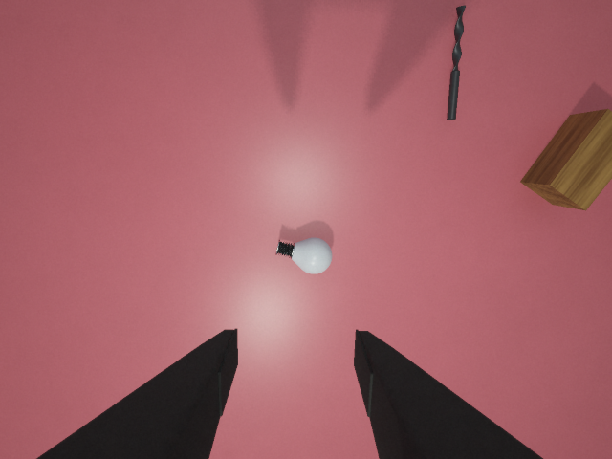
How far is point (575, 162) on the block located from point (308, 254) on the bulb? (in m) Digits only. 0.215
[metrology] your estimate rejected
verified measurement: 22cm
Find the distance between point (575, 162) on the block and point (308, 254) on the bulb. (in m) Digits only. 0.22
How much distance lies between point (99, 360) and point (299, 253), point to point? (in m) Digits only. 0.228
